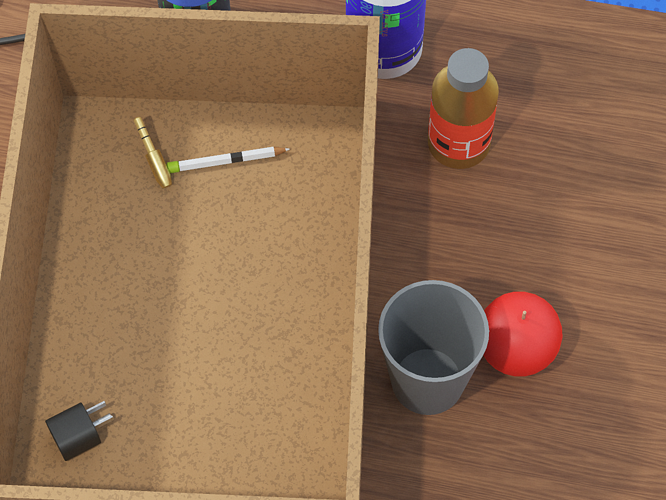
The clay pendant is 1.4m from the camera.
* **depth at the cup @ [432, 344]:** 1.3m
